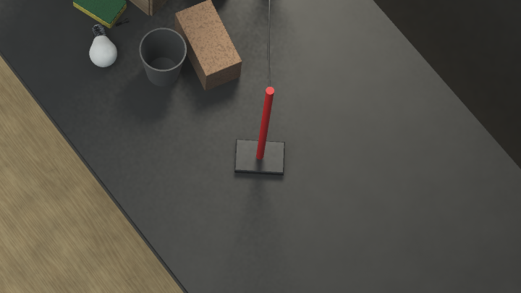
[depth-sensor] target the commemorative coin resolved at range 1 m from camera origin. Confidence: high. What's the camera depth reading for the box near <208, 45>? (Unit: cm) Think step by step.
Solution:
Actual size ≈ 8.8 cm
Edges: (188, 54), (228, 34)
Size in pixels = sqrt((228 - 188)^2 + (54 - 34)^2) = 45 px
Focal length ≈ 1780 px
Depth = focal length * actual size / size in pixels = 1780 * 8.8 / 45 = 348.1 cm
